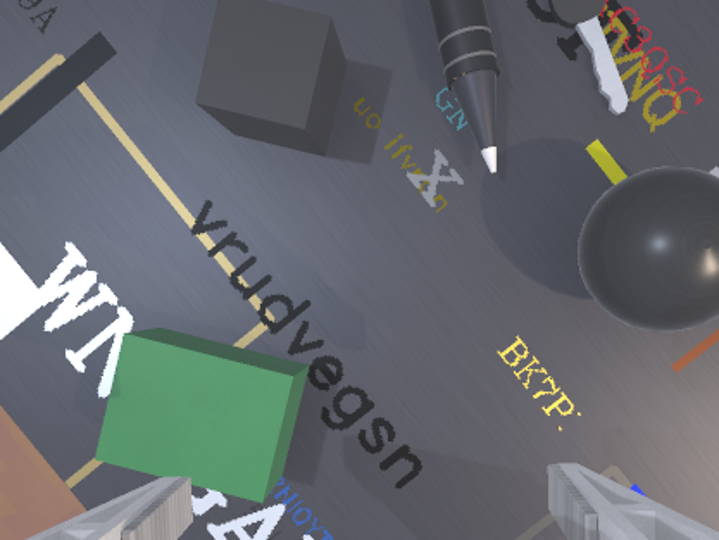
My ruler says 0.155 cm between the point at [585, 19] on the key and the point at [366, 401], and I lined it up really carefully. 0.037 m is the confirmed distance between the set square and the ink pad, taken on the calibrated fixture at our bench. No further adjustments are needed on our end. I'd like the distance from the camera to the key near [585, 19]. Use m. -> Roughly 0.184 m.
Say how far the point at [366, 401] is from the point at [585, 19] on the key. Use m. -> 0.155 cm can't be right. It looks like about 0.155 m.
